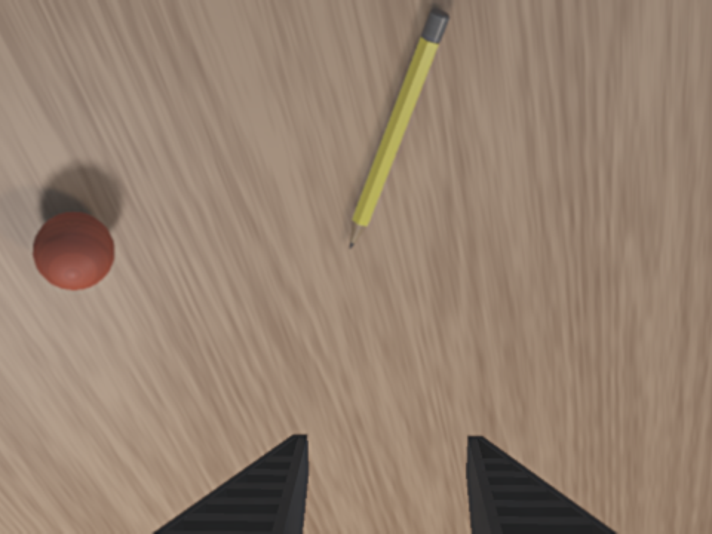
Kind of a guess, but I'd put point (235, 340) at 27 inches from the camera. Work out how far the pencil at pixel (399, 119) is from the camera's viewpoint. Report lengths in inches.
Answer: 18
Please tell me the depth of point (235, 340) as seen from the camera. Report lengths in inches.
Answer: 21
